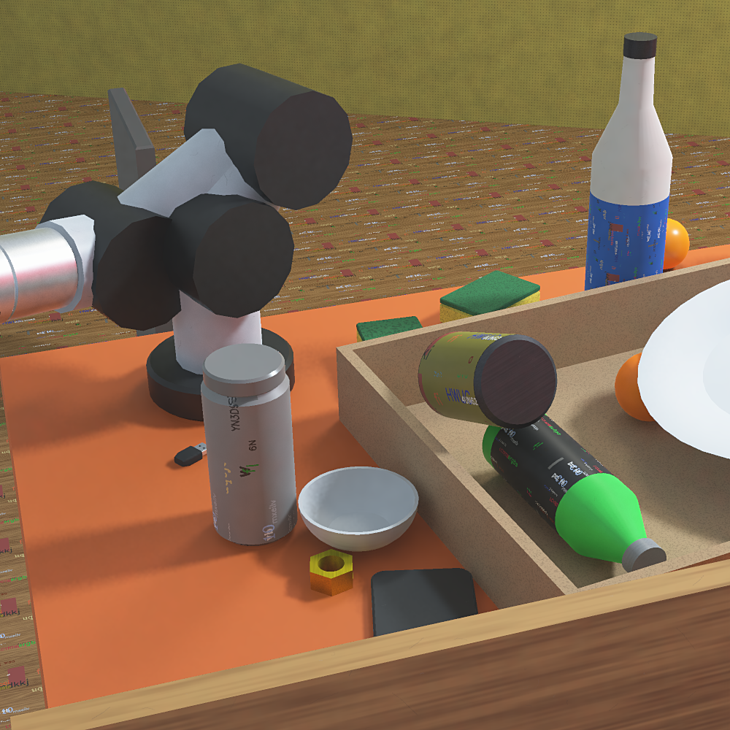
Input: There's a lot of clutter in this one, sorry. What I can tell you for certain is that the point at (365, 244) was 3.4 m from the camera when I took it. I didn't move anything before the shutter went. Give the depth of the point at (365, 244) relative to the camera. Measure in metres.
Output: 3.4 m
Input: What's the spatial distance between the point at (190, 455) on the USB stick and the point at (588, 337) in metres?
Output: 0.395 m
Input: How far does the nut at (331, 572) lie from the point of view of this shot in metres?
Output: 0.996 m
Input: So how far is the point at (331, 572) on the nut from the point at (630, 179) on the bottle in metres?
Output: 0.489 m
